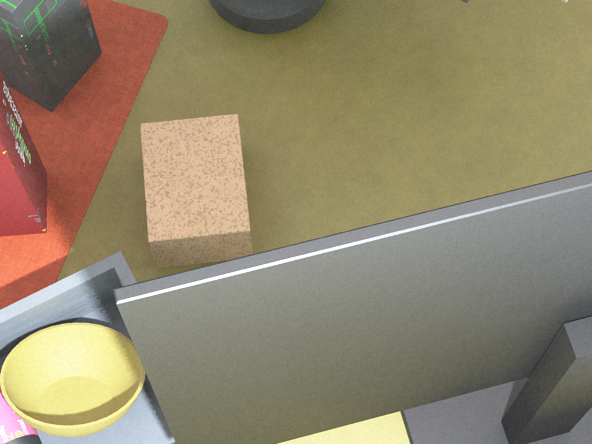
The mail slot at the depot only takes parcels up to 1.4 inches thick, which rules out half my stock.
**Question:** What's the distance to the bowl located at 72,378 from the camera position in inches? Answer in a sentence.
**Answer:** The bowl located at 72,378 sits about 41.4 inches away.

